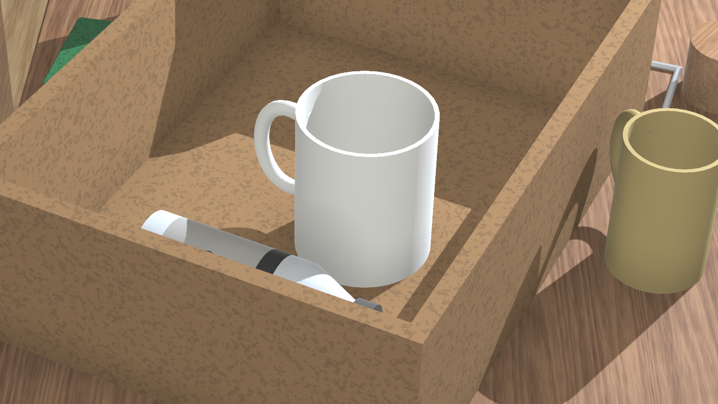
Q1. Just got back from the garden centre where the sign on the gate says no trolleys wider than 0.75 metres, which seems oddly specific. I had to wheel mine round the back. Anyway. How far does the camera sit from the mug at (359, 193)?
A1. Approx. 1.067 metres.

